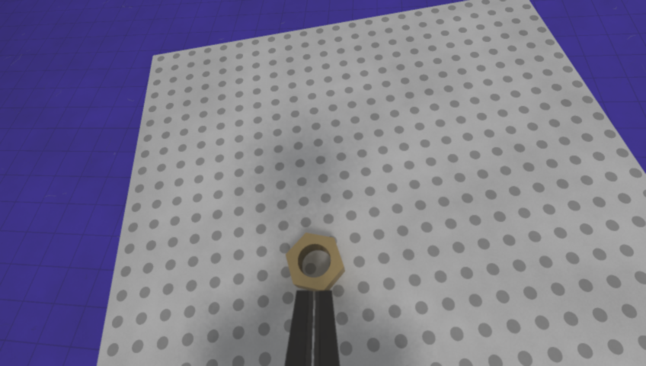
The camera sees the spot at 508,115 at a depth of 24 cm.
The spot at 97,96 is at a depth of 30 cm.
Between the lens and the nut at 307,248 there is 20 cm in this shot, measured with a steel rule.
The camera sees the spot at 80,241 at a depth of 24 cm.
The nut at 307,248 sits 20 cm from the camera.
